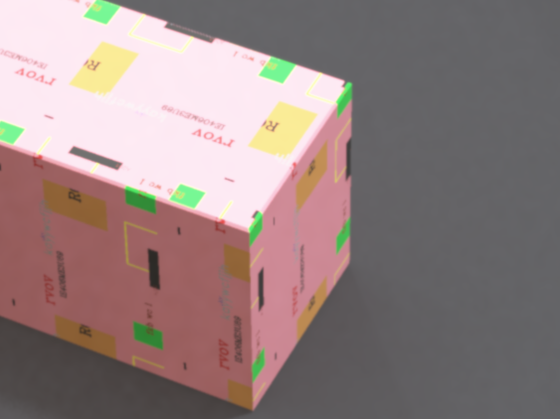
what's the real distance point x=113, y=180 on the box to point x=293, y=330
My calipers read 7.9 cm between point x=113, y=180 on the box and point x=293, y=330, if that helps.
7.9 cm
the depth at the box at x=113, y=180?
79.5 cm
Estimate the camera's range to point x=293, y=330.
84.4 cm
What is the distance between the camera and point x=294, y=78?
82.1 cm
